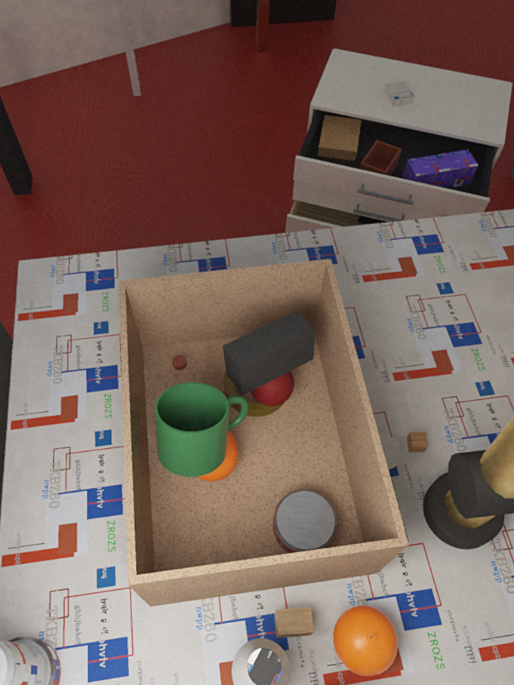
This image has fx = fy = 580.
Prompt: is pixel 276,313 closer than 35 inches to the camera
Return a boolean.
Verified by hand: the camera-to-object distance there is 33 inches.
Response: True.

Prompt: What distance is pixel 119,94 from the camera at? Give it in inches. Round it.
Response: Roughly 95 inches.

